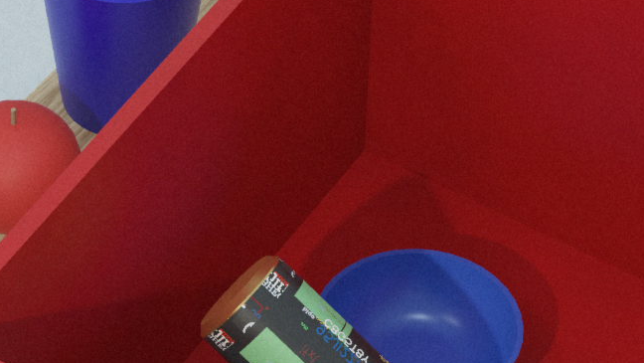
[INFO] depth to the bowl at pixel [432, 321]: 2.9 m
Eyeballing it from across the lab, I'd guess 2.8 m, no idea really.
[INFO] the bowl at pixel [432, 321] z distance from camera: 2.9 m
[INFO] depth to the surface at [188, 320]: 2.8 m
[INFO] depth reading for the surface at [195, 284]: 2.8 m
